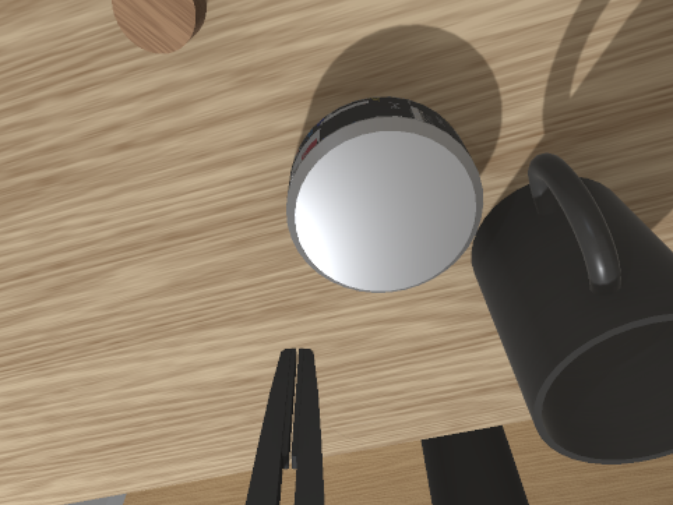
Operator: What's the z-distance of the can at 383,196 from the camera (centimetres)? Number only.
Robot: 21.9
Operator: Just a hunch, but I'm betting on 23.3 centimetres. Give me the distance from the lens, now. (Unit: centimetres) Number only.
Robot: 21.9
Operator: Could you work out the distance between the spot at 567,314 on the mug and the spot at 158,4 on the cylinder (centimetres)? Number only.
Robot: 18.4
